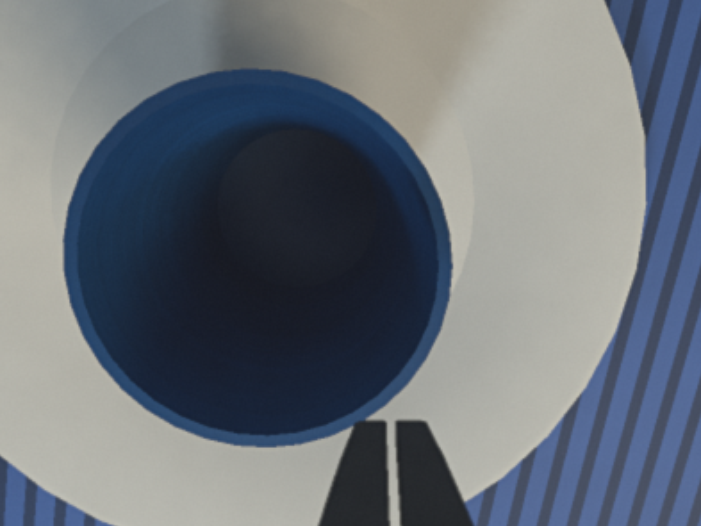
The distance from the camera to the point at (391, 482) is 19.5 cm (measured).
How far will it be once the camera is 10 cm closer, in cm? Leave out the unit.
9.5
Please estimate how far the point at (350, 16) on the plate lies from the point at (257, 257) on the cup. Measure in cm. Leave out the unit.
6.4
